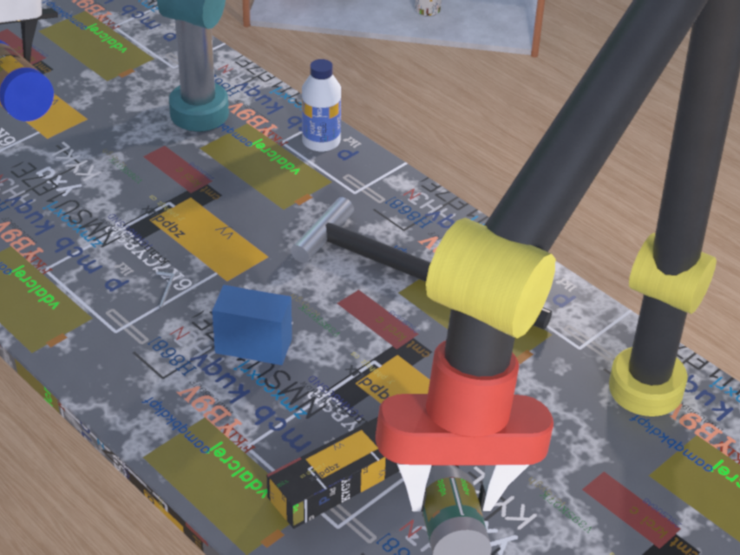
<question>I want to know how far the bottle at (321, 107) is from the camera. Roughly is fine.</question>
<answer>191 cm</answer>
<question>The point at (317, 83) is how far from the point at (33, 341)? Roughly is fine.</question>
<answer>51 cm</answer>
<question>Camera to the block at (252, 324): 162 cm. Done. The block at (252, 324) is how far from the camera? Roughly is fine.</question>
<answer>162 cm</answer>
